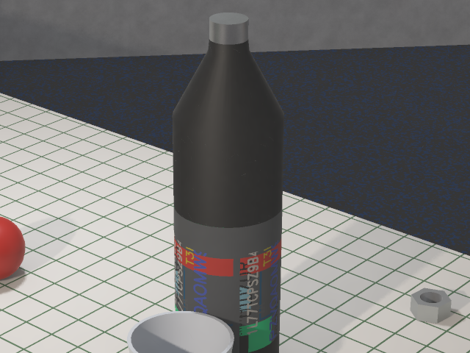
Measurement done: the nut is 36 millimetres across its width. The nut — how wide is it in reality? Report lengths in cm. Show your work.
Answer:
Physical span: about 3.6 cm (as stated)
No estimate is needed, so the answer is 3.6 cm.
